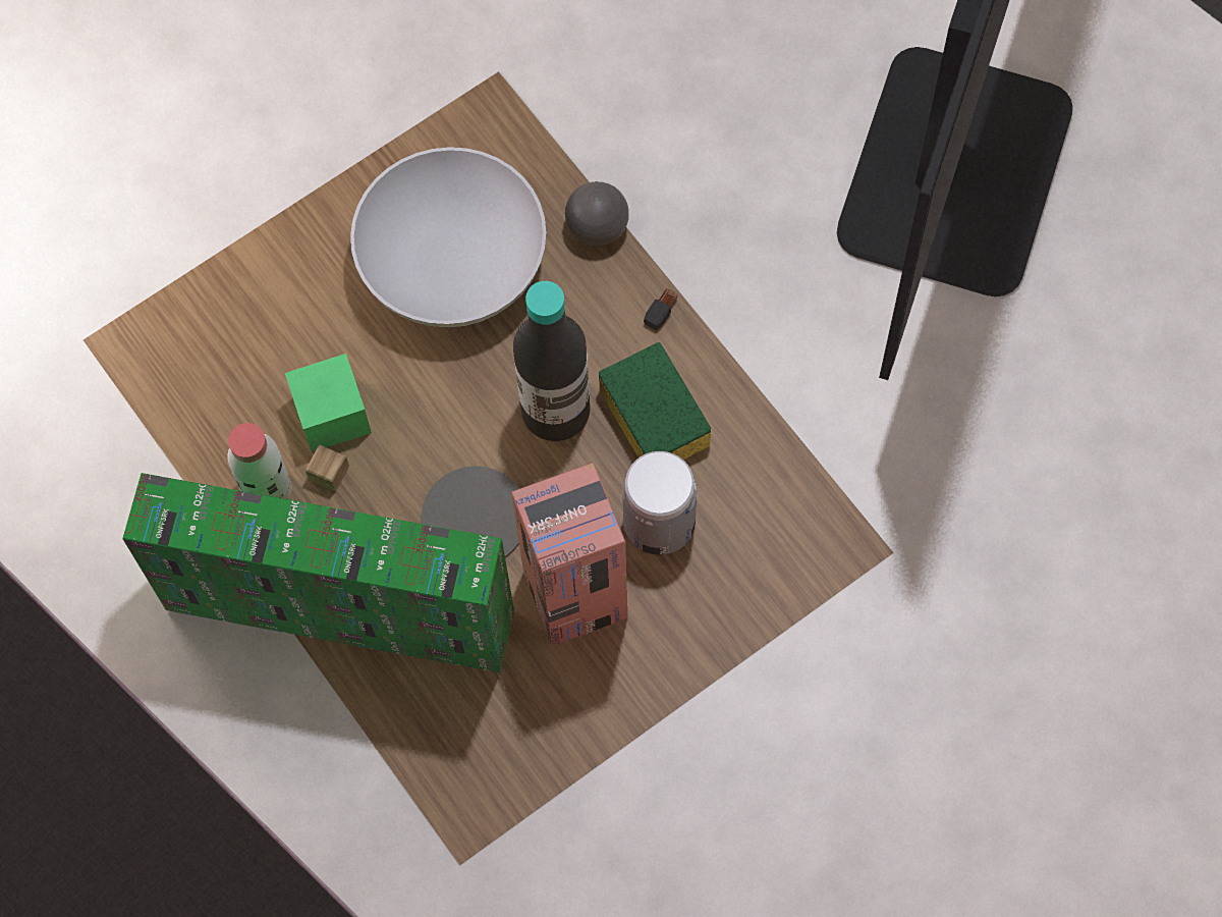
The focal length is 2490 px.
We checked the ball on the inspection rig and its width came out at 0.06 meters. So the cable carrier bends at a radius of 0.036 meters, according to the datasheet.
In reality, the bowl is 0.18 meters wide.
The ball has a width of 0.06 meters.
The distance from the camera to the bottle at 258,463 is 2.22 meters.
